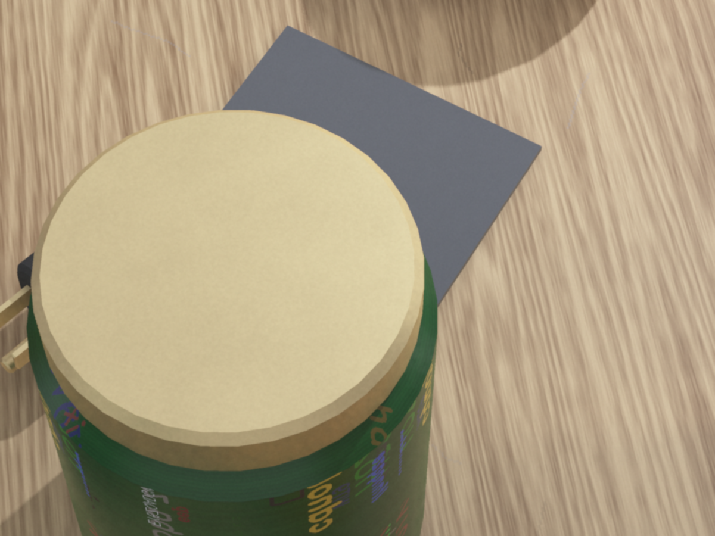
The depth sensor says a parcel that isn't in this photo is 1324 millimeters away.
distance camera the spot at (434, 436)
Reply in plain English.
The depth is 505 millimeters.
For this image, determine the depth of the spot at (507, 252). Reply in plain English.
The camera is 534 millimeters from the spot at (507, 252).
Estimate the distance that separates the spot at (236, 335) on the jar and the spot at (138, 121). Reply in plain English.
I'd say 187 millimeters.
